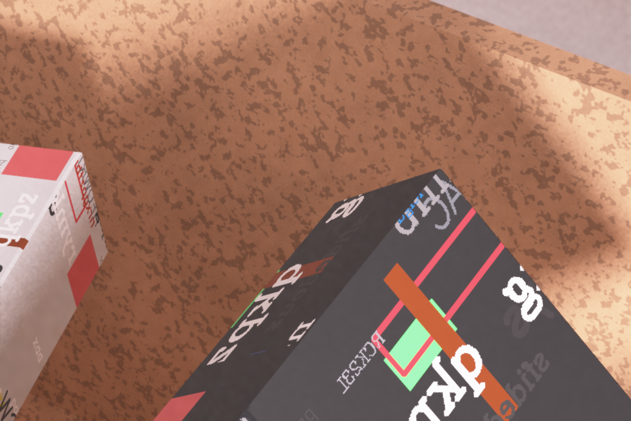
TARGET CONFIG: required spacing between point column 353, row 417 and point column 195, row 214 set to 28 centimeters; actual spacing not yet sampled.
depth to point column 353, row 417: 41.1 centimeters
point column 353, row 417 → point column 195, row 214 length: 27 centimeters
